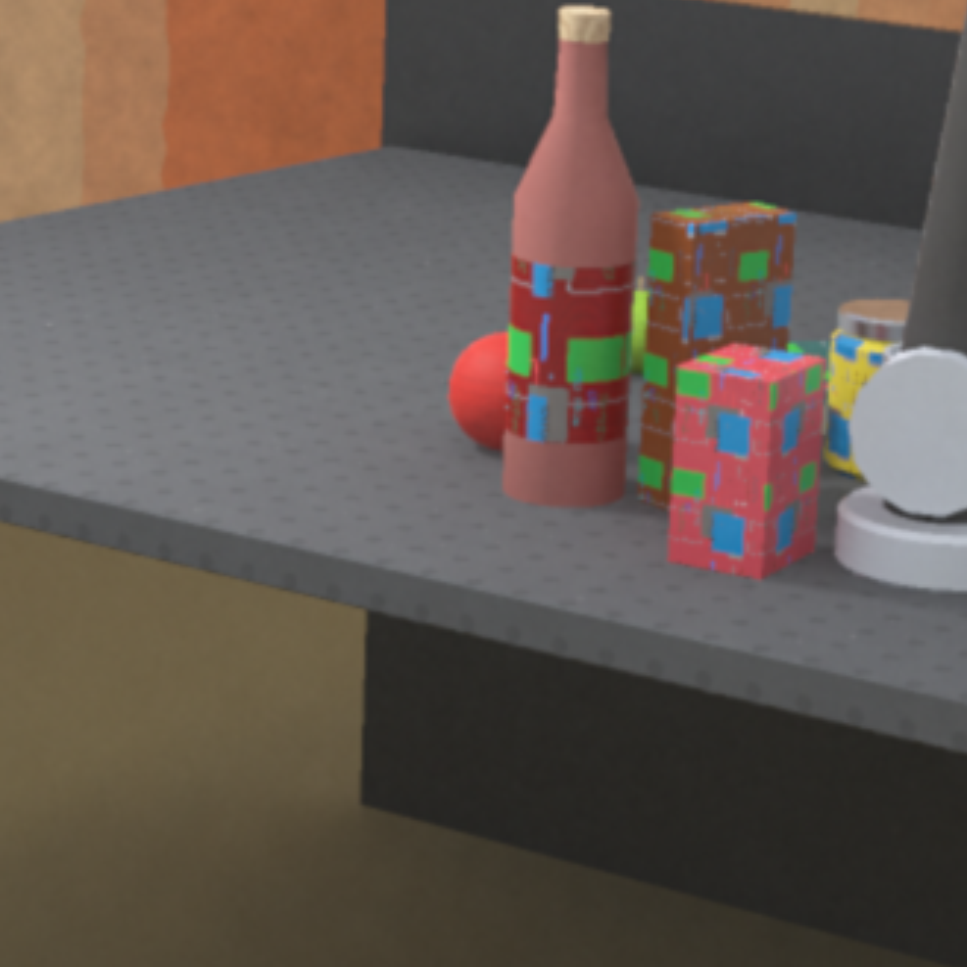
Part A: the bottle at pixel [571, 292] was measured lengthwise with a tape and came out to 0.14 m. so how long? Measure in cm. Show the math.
Actual size ≈ 14.0 cm (from the question)
There's nothing to calculate: the length is 14.0 cm.
